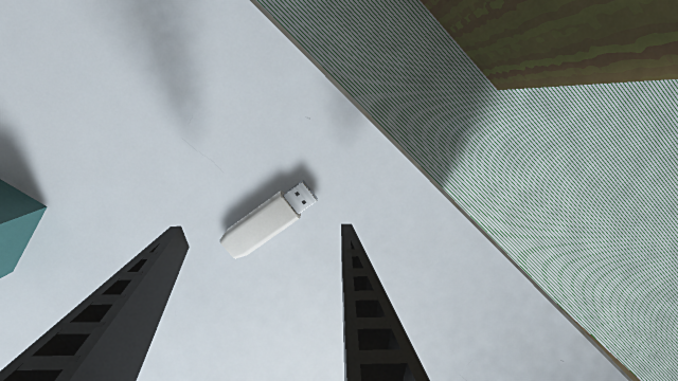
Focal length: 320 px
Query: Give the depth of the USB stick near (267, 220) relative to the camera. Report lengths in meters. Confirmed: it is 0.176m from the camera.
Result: 0.176
